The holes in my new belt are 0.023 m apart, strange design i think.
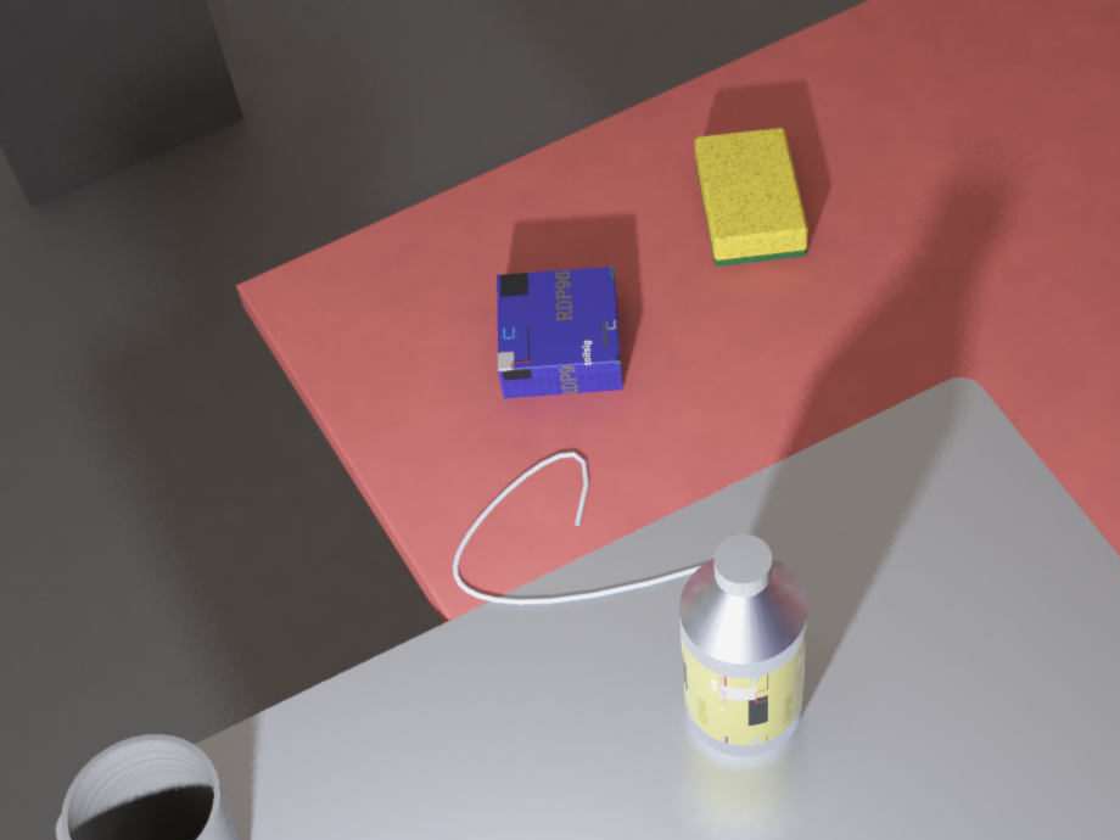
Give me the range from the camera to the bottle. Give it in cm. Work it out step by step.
Real size ≈ 6.6 cm
Opposite edges: (682, 645), (805, 645)
Size in pixels = 805 − 682 = 123 px
Focal length ≈ 1790 px
Distance from the camera = focal length × real size ÷ size in pixels = 1790 × 6.6 ÷ 123 = 96.0 cm
